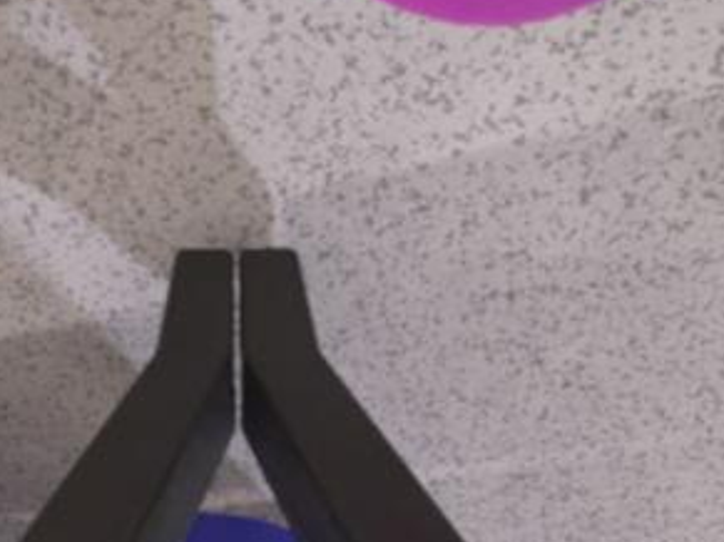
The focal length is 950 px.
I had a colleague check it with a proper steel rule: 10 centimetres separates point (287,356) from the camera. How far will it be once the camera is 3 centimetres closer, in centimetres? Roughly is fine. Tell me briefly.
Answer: It works out to 7 centimetres.
